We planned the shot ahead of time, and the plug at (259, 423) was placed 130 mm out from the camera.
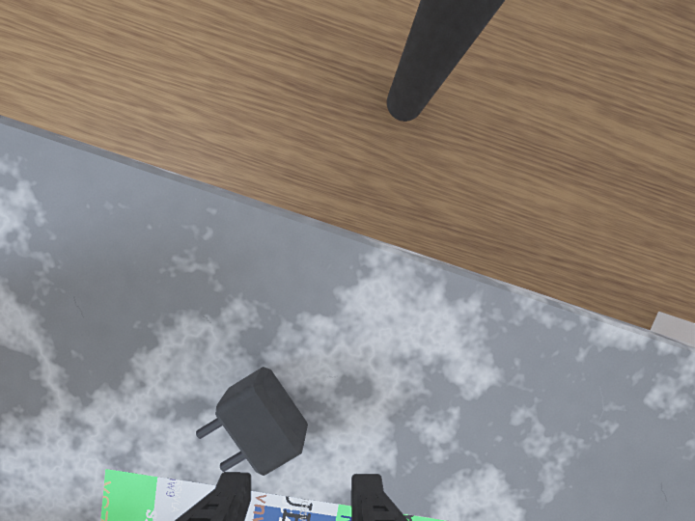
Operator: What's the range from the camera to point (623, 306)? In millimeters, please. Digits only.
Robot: 790
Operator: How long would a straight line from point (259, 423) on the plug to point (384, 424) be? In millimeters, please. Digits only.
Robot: 47
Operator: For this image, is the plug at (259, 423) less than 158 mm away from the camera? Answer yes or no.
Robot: yes
